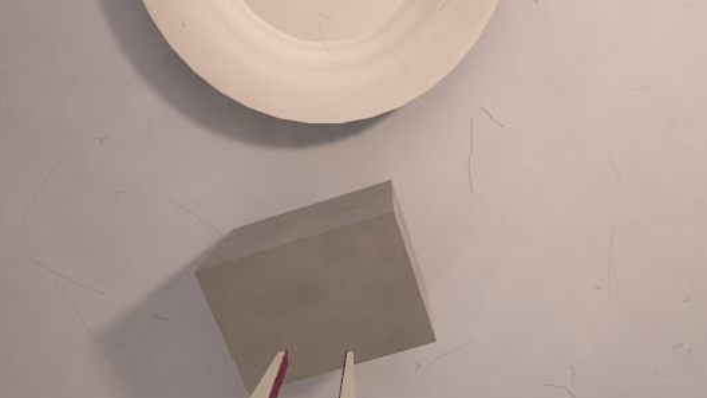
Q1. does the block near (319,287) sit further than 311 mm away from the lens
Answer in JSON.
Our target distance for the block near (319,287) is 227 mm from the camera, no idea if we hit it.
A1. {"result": false}

